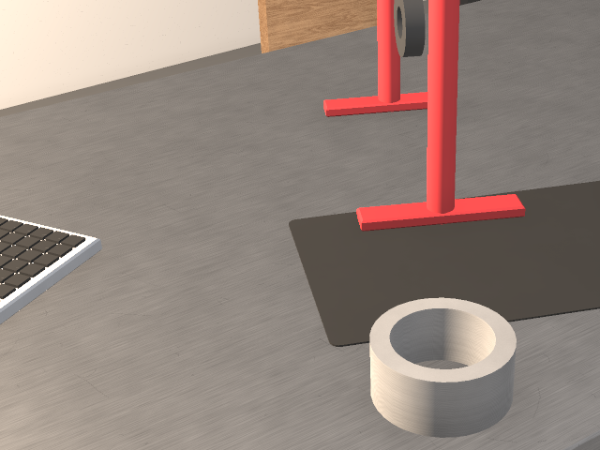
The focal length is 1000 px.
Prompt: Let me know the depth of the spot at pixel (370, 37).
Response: 147.5 cm

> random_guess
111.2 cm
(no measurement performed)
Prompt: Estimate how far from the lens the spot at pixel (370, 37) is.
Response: 147.5 cm

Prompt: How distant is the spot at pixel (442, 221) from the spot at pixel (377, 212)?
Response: 6.3 cm

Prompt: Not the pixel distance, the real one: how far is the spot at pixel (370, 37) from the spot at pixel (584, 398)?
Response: 86.2 cm

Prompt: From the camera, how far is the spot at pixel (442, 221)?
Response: 95.5 cm

